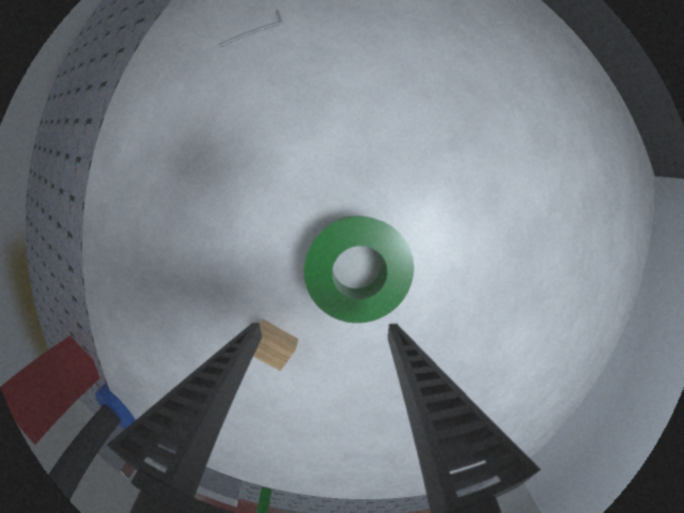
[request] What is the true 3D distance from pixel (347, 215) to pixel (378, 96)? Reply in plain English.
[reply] roughly 0.085 m
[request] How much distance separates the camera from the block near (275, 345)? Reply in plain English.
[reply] Its depth is about 0.144 m.
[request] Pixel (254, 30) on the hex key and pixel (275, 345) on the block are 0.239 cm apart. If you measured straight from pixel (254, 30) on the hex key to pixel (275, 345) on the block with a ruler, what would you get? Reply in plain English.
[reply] Roughly 0.239 m. The 0.239 cm figure must have the wrong number or unit.
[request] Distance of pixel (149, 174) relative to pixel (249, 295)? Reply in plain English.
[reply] 0.13 m
